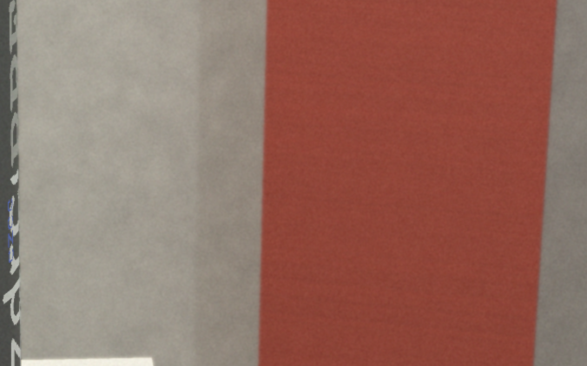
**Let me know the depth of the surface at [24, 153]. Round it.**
Roughly 3.3 m

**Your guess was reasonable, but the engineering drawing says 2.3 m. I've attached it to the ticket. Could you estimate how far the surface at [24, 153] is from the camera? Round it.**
2.3 m

